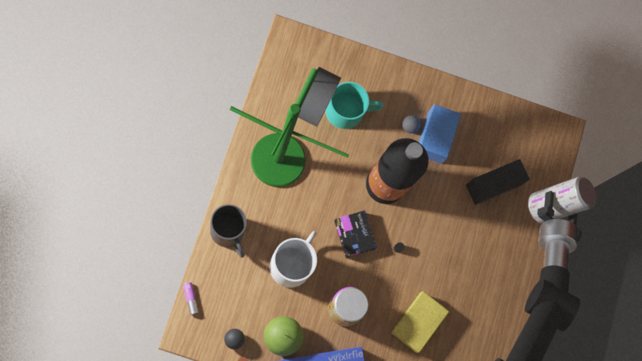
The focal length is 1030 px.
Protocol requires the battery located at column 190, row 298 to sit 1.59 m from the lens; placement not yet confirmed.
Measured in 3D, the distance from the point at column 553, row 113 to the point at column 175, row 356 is 1.35 m.
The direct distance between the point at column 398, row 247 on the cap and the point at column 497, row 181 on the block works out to 0.25 m.
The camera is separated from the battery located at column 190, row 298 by 2.13 m.
